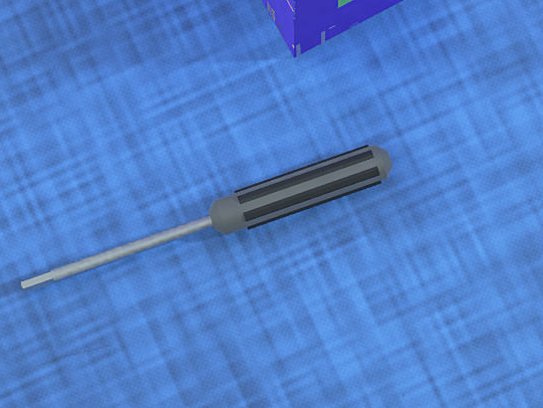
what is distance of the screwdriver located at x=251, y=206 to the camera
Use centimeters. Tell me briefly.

Estimated at 90.4 cm.

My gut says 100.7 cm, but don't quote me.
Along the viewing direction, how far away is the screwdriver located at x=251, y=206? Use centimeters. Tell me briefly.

About 90.4 cm from the camera.

